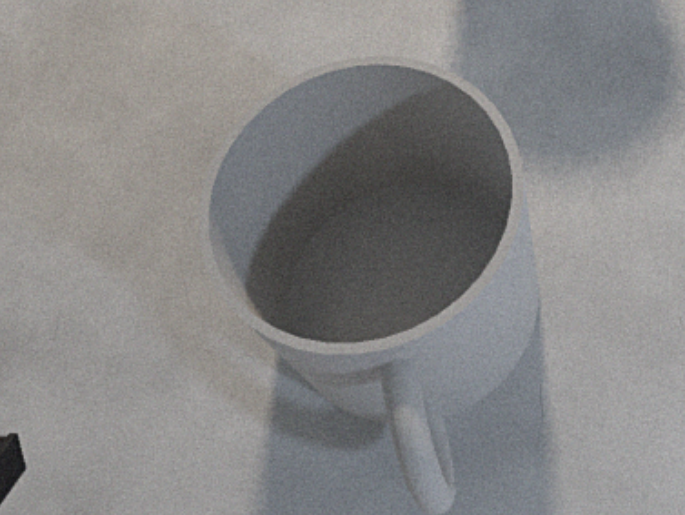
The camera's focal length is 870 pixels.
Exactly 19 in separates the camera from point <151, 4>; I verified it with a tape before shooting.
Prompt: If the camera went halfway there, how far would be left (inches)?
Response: 9.5 in

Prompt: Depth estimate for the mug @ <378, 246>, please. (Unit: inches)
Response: about 15.1 in

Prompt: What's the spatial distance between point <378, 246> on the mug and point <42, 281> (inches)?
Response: about 6.5 in

